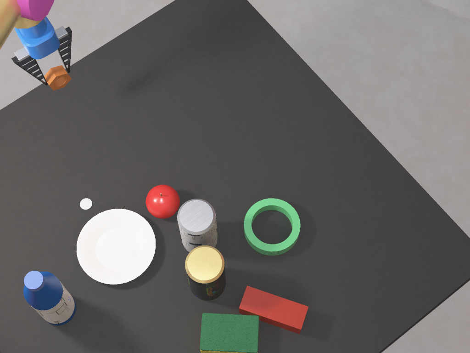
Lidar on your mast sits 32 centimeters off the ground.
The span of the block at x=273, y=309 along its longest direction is 11 centimeters.
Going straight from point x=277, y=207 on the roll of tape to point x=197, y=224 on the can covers 19 centimeters.
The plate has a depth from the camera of 144 centimeters.
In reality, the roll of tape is 10 centimeters wide.
